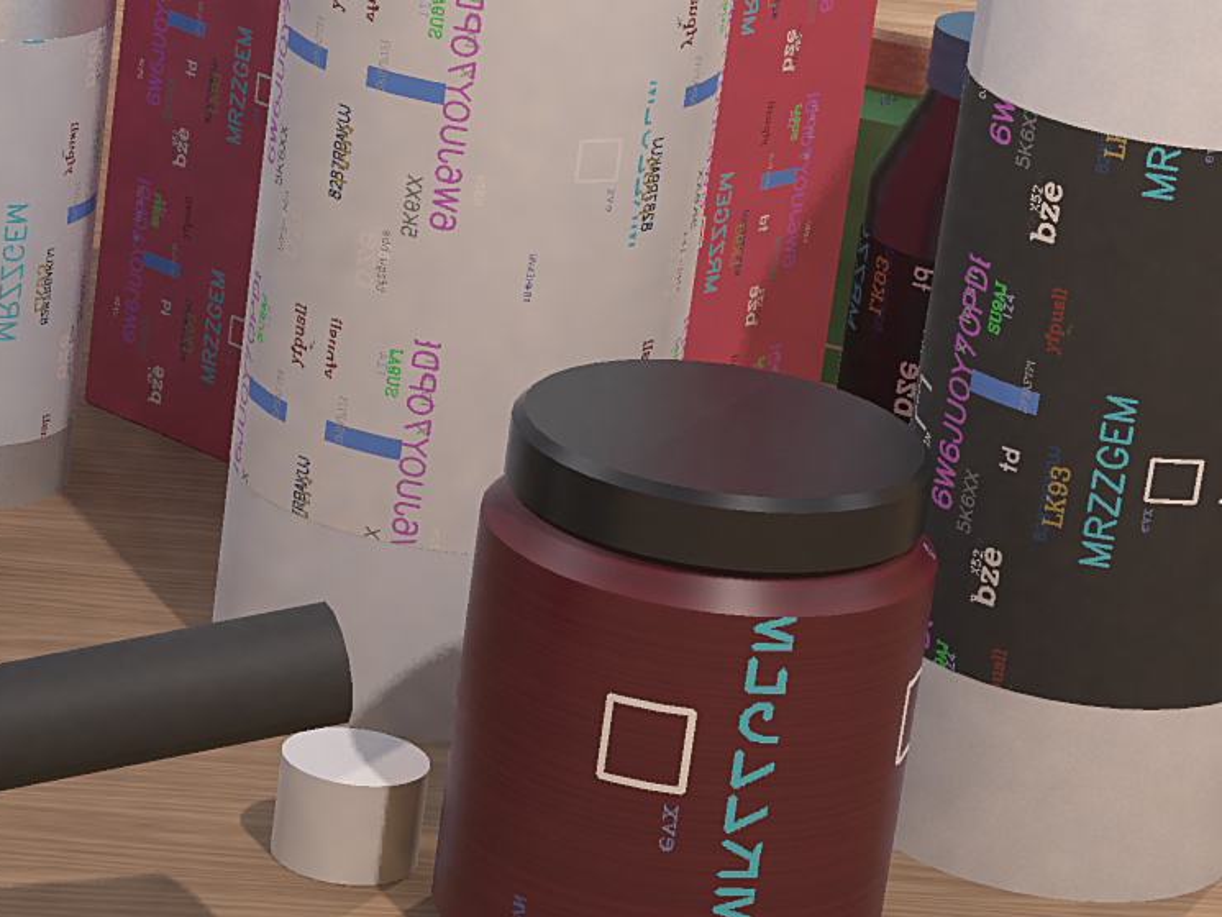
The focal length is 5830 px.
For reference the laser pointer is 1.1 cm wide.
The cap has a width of 2.7 cm.
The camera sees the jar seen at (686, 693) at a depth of 101.2 cm.
